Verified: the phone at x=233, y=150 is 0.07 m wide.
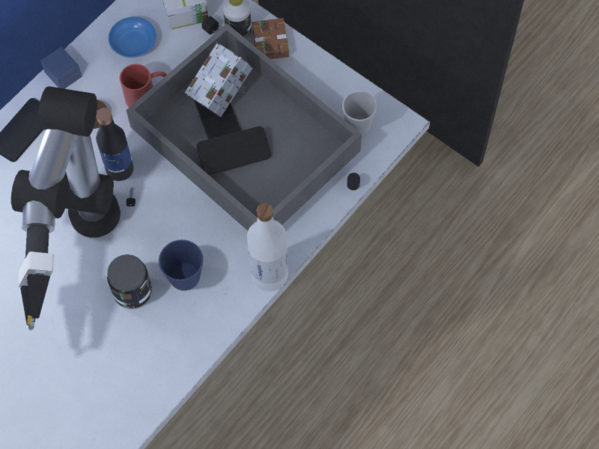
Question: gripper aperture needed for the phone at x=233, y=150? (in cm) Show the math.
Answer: True size = 7.0 cm (as stated)
No estimate is needed, so the answer is 7.0 cm.
